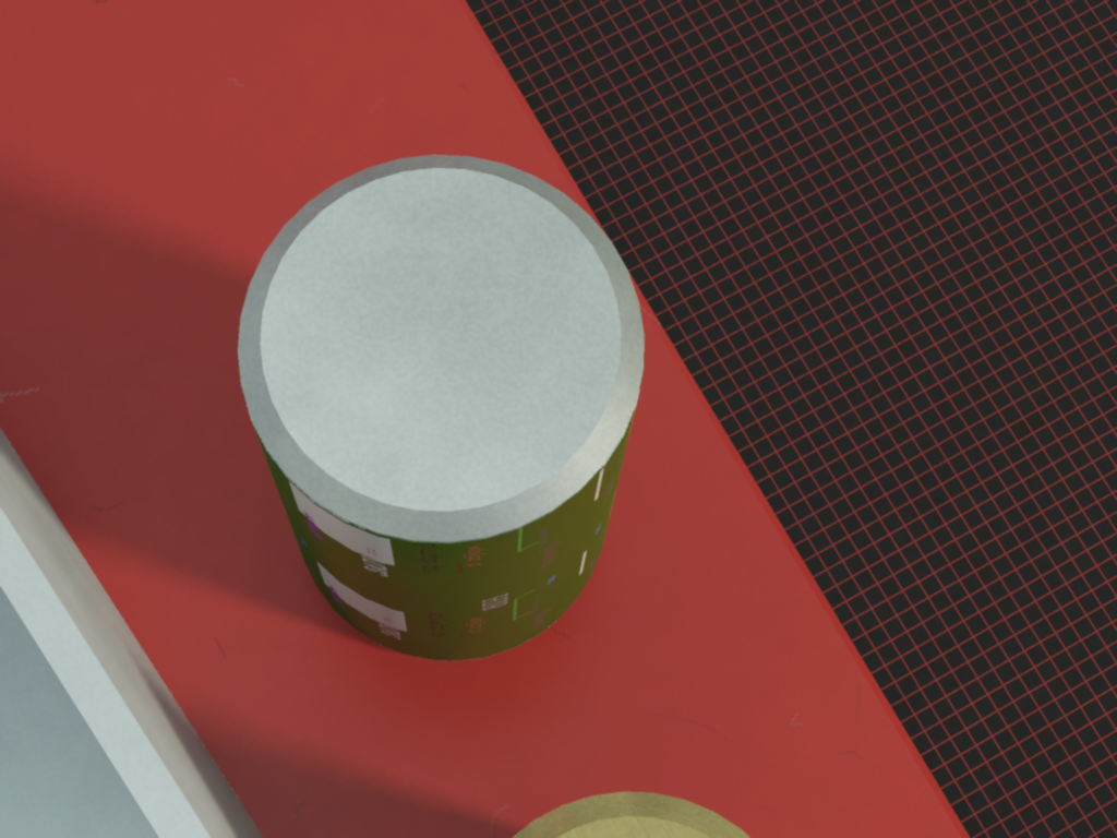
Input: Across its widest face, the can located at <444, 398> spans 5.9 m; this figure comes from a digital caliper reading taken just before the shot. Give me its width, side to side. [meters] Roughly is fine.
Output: It looks closer to 0.06 m, so I'd double-check that 5.9 m.
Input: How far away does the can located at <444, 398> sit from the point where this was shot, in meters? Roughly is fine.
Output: 0.35 m
